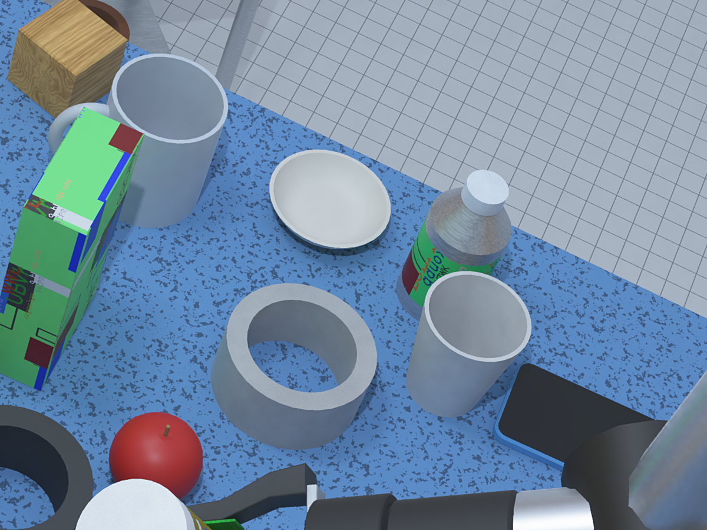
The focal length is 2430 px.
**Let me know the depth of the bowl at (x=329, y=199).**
That's 6ft.

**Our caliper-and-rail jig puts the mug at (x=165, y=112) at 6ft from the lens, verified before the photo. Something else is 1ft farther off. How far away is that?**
That comes to 7ft.

